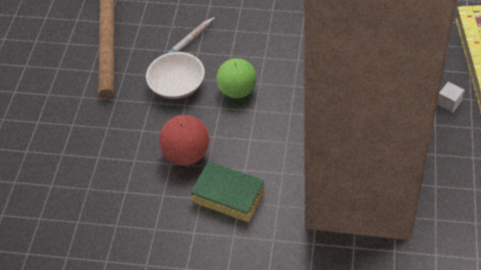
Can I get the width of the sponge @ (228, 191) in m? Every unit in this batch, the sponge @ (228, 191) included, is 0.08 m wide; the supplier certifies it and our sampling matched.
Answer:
0.08 m.
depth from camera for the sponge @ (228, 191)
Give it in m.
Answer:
1.51 m.
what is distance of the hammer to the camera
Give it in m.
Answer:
1.81 m.
